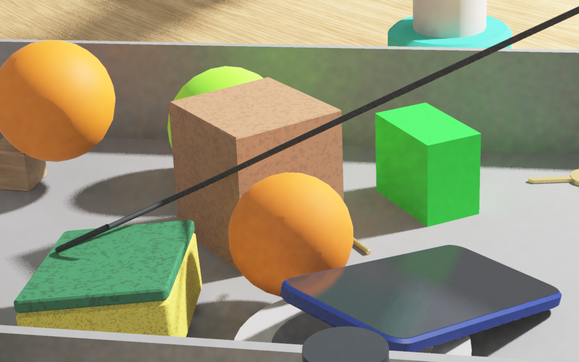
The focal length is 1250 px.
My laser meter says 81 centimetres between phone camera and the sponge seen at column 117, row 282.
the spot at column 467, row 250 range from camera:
95 centimetres
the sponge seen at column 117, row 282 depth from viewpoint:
81 centimetres
